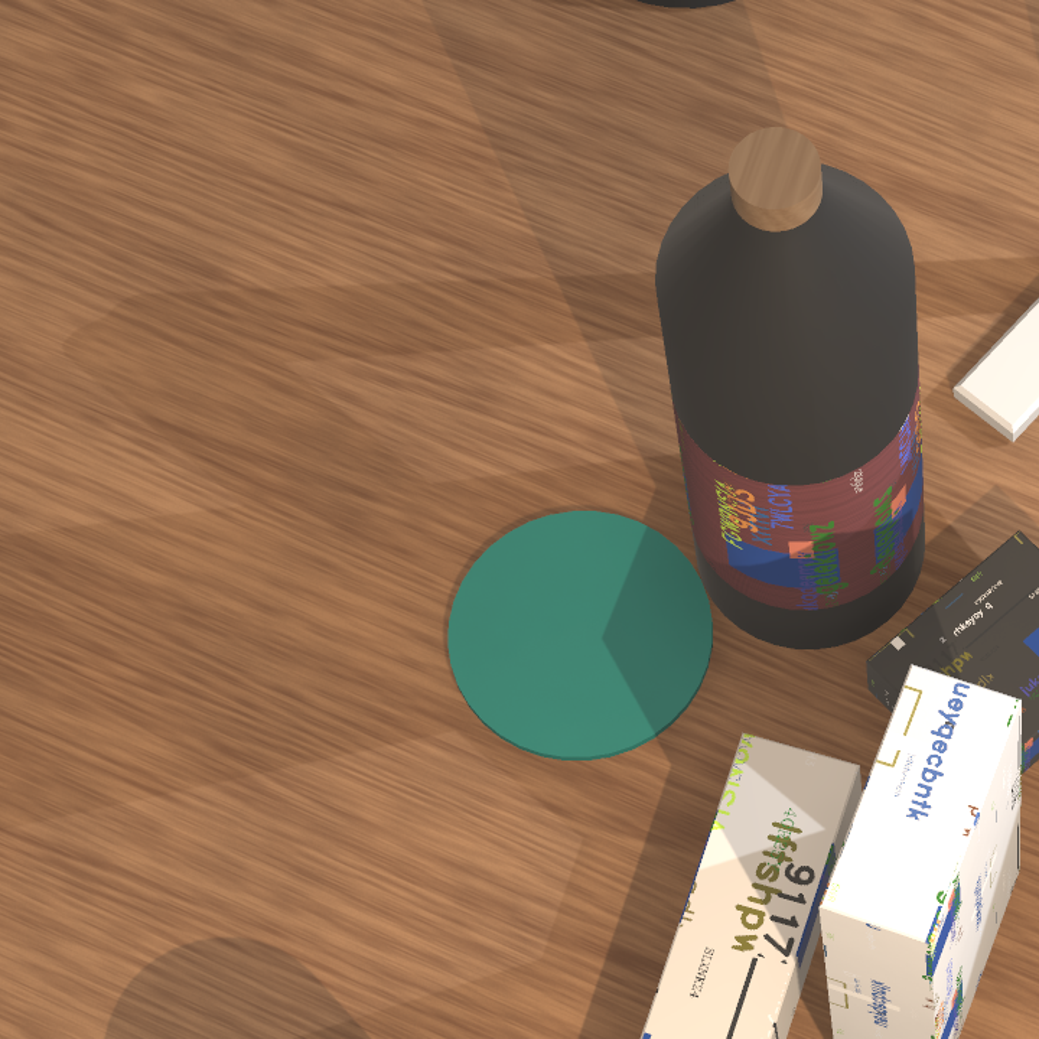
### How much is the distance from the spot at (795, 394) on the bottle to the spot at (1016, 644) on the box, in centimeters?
roughly 21 cm

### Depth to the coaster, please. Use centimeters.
roughly 182 cm

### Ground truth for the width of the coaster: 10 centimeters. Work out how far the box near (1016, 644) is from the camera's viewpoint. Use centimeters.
roughly 177 cm

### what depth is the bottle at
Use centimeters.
roughly 160 cm

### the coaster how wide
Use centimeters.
10 cm

